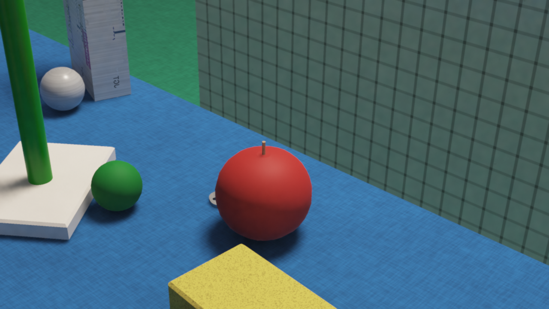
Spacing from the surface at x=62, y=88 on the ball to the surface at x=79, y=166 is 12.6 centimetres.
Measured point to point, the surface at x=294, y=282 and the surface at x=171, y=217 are 15.4 centimetres apart.
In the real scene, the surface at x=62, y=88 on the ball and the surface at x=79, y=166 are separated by 12.6 centimetres, point to point.
